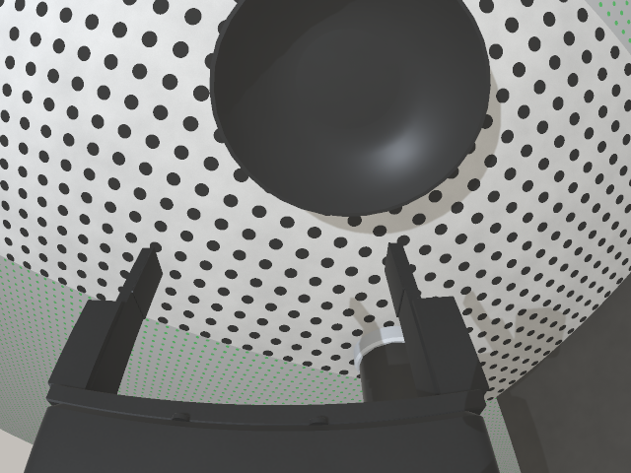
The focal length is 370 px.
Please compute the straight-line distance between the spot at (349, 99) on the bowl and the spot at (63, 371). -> Just about 245 millimetres.
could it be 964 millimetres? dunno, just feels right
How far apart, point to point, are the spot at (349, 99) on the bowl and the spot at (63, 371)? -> It's about 245 millimetres.
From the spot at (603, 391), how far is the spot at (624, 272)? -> About 176 millimetres apart.
